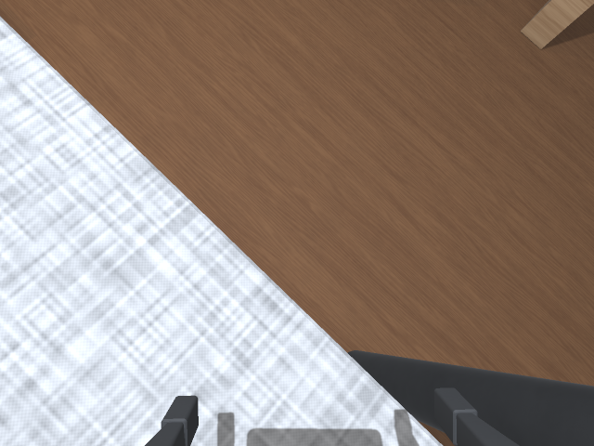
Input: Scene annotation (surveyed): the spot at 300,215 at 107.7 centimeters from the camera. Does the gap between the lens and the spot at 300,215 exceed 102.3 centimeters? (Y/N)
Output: Y
